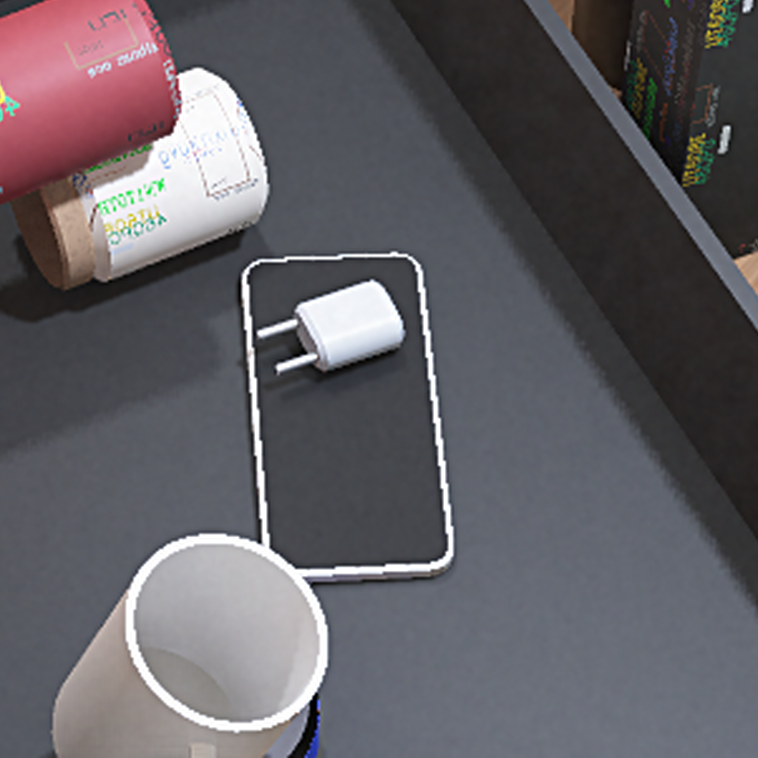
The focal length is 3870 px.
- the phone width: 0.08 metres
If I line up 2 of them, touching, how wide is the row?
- 0.16 metres
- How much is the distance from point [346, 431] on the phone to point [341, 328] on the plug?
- 0.04 metres
